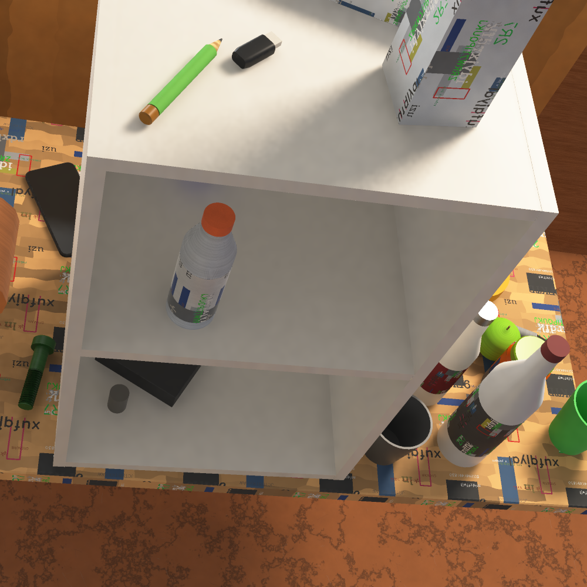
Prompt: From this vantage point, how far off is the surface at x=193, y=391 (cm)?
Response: 133.4

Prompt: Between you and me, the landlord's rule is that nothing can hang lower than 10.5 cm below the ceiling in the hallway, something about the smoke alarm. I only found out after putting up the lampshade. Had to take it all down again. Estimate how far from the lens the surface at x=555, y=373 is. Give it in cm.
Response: 152.2

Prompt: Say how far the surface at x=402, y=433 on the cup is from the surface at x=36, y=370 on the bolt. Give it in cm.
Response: 51.3

